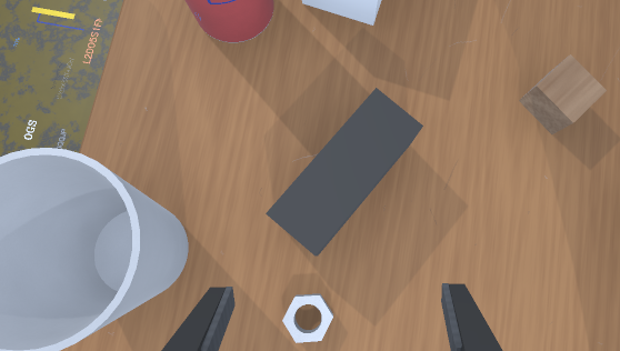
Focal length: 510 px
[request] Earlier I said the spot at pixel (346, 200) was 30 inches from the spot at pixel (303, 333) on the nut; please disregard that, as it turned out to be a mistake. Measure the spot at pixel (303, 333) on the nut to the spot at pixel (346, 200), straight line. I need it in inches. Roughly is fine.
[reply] 3 inches
